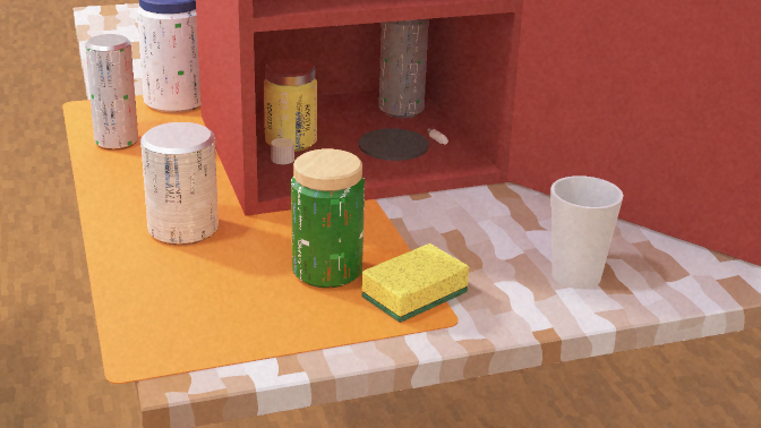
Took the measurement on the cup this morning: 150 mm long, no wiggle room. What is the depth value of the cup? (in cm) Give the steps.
Physical span = 15.0 cm (from the question)
Opposite edges: (587, 177), (587, 288)
Span in pixels = 288 − 177 = 111 px
Focal length ≈ 1050 px
Distance = focal length × physical span ÷ span in pixels = 1050 × 15.0 ÷ 111 = 141.9 cm
